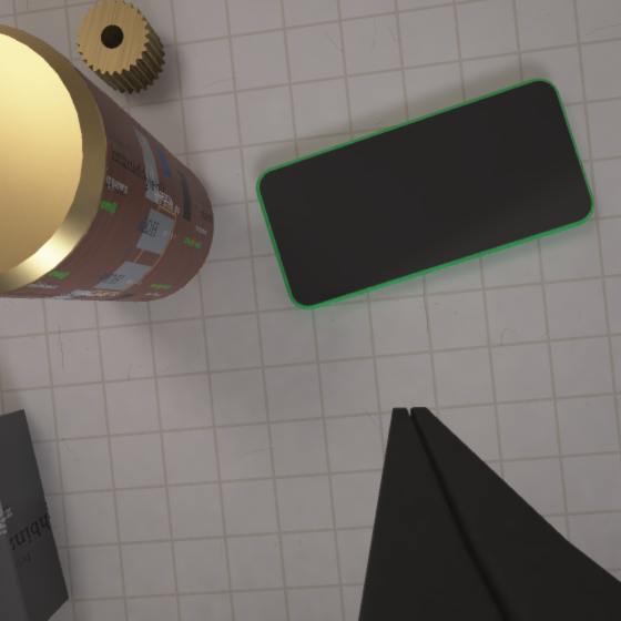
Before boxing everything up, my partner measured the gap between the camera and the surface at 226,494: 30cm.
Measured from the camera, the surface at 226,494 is 30cm away.
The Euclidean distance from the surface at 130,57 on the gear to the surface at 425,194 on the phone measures 19.6cm.
